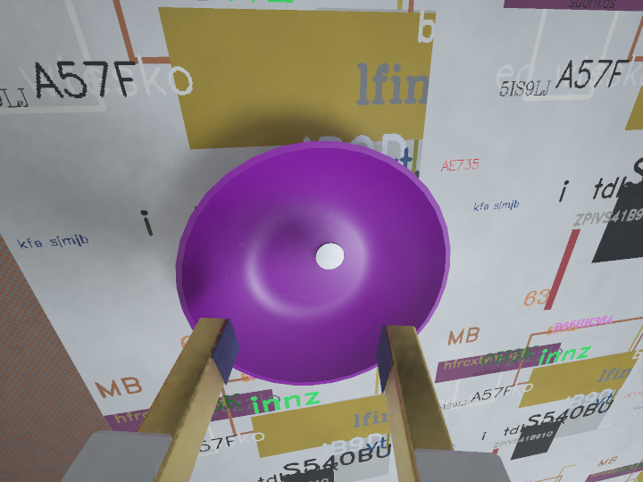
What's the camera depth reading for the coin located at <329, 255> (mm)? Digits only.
165
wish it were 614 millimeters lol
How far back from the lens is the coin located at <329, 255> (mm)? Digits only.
165
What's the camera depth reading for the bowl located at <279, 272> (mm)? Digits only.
167
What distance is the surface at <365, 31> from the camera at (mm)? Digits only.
128
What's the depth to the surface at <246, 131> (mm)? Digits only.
136
